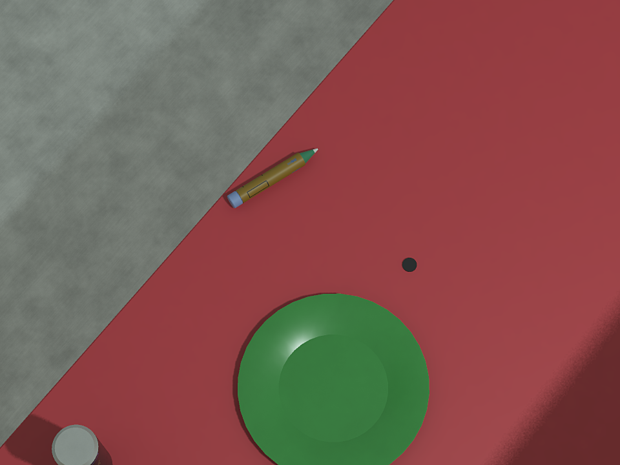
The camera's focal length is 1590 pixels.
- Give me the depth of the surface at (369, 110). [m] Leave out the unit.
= 2.07
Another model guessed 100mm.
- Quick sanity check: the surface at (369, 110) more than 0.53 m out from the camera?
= yes
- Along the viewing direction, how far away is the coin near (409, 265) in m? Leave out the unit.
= 2
